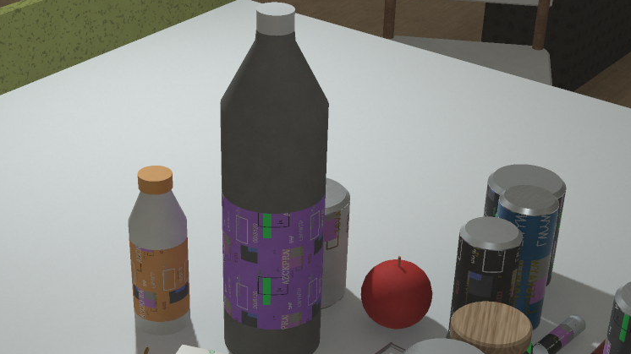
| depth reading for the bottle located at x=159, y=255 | 103 cm |
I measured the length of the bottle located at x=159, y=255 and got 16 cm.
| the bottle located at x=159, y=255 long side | 16 cm |
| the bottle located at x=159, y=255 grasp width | 5 cm |
